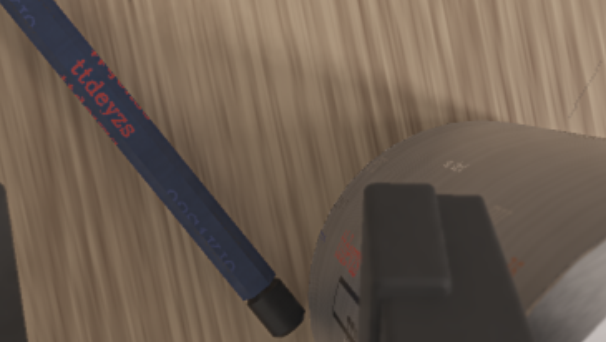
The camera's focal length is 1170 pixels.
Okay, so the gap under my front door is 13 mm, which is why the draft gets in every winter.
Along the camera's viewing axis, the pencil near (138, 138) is 214 mm out.
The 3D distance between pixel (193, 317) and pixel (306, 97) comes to 47 mm.
